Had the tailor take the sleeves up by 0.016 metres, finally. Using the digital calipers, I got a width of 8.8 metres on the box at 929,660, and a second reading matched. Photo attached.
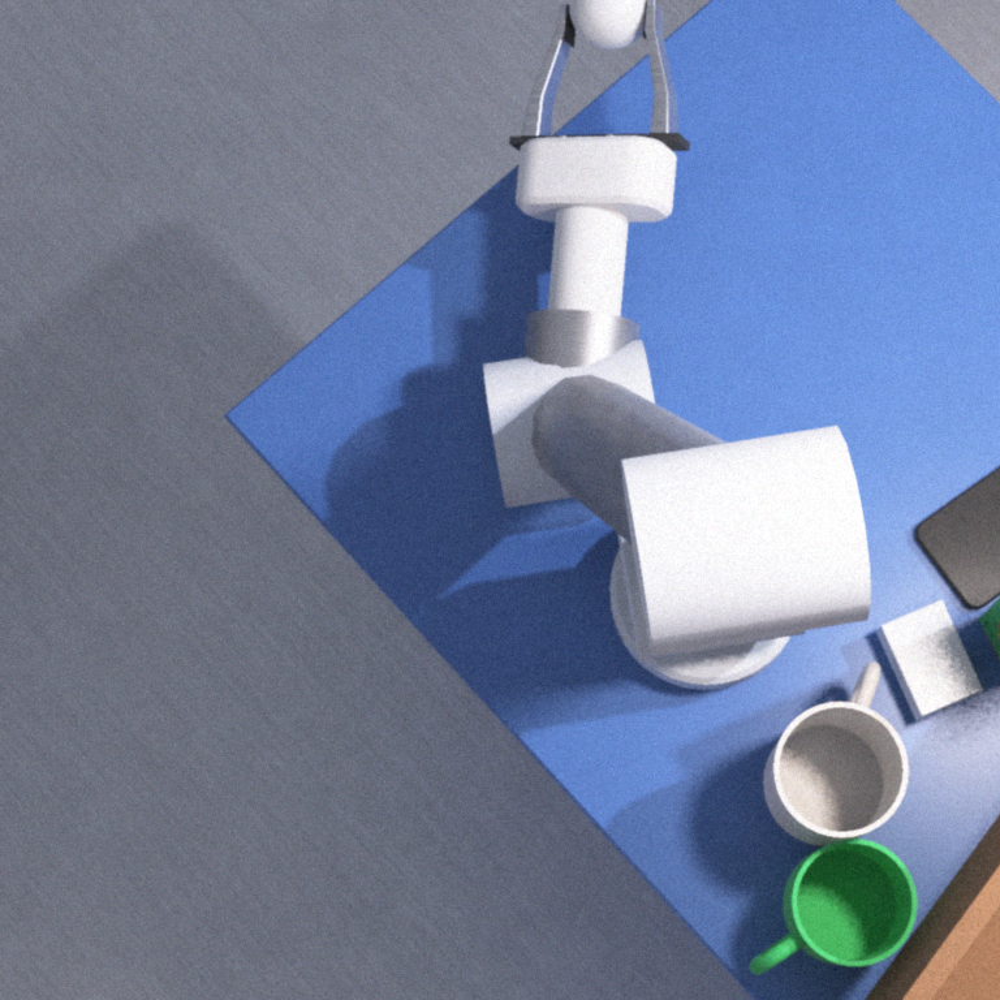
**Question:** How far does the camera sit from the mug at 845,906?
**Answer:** 1.32 metres.

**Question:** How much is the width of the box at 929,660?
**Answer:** About 0.05 metres, going by the photo. Is 8.8 metres a typo?

